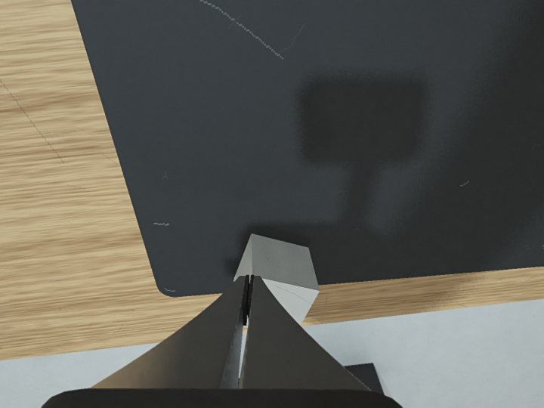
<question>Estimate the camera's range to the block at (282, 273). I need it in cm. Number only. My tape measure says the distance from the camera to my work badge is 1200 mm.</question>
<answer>18</answer>
